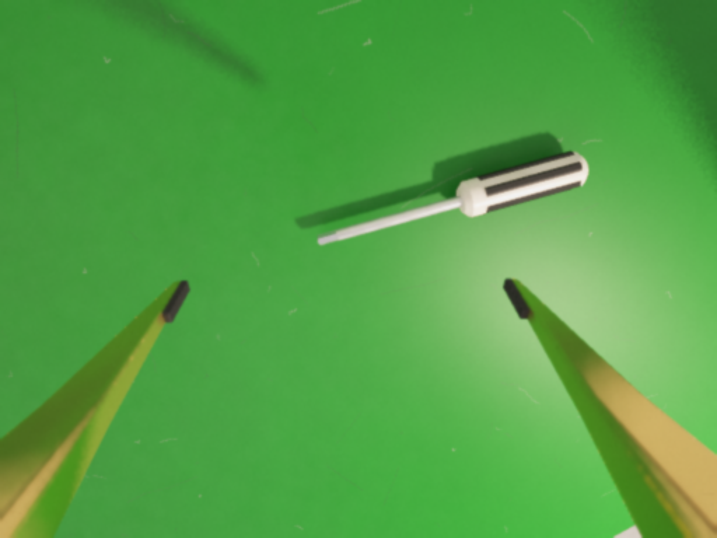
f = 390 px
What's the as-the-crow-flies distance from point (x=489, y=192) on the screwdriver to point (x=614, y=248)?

10.3 cm

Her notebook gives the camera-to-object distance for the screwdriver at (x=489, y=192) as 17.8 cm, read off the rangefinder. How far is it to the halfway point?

8.9 cm

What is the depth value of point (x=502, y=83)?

17.8 cm

